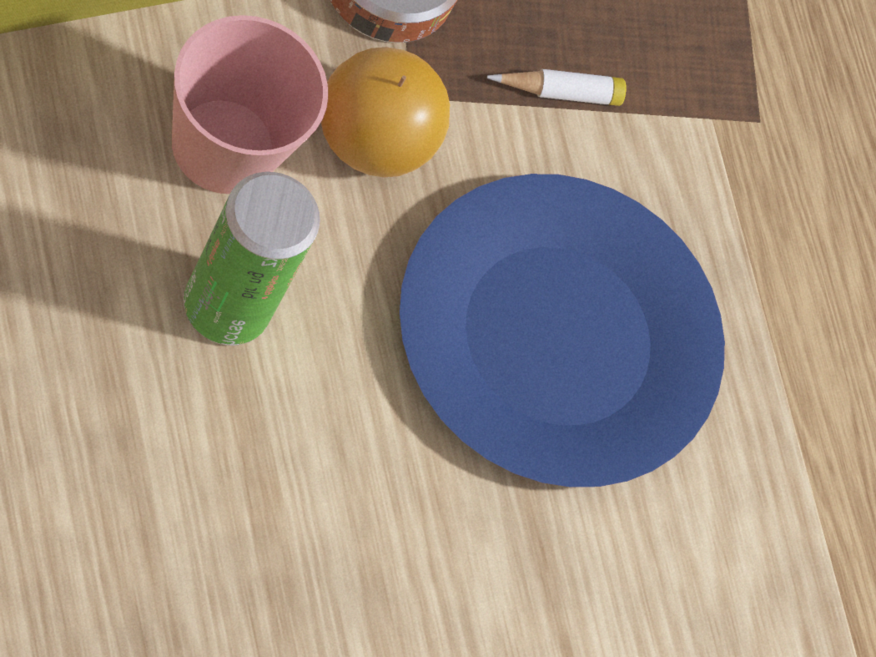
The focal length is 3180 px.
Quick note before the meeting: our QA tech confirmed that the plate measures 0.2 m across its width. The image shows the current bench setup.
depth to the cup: 1.9 m
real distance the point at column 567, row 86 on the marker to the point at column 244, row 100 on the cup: 0.2 m
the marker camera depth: 1.9 m
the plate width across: 0.2 m
